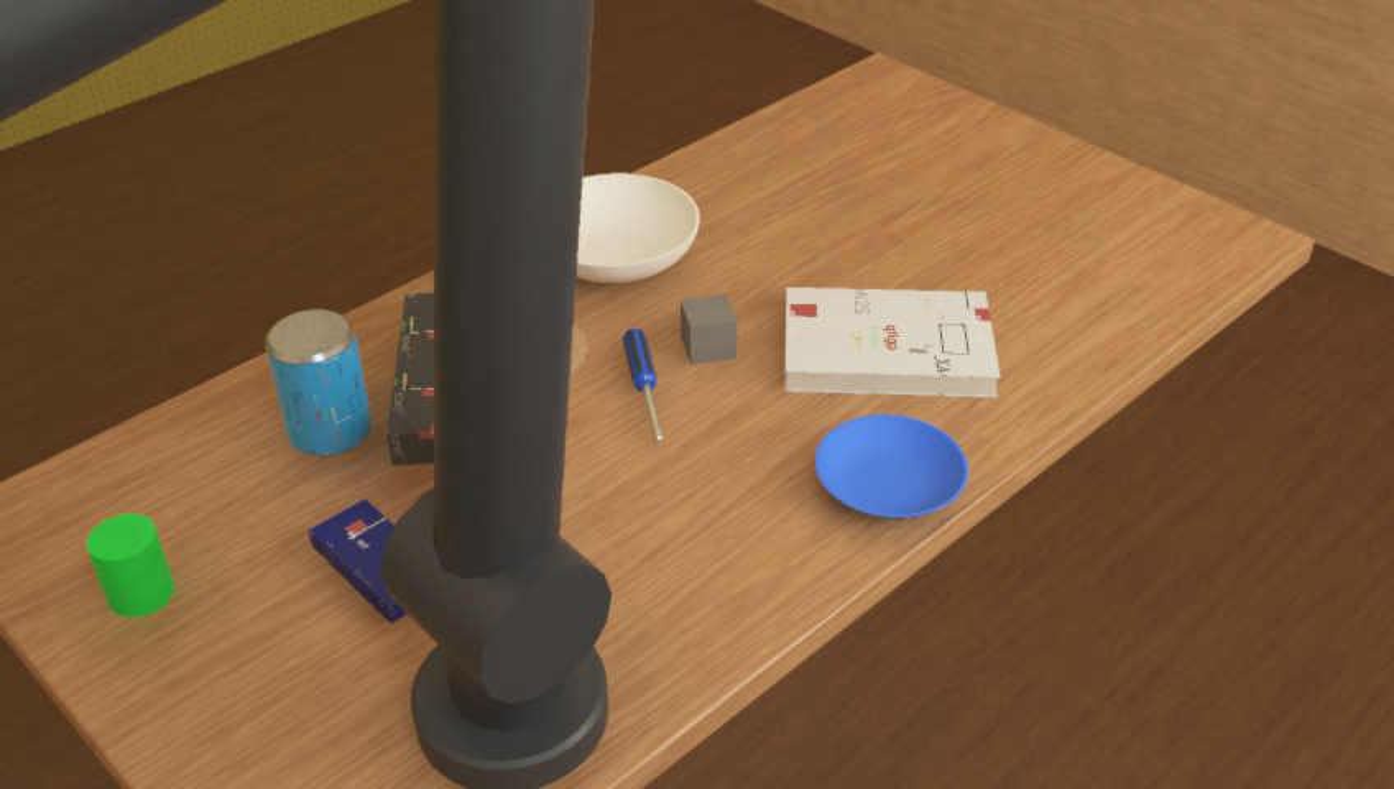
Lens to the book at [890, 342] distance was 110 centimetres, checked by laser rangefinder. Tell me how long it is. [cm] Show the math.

Depth = 110.0 cm (your figure)
Edge pixels: (786, 339), (994, 344)
Apparent size = sqrt((994 - 786)**2 + (344 - 339)**2) = 208 px
Focal length ~ 1480 px
Actual size = depth * apparent size / focal length = 110.0 * 208 / 1480 = 15.5 cm
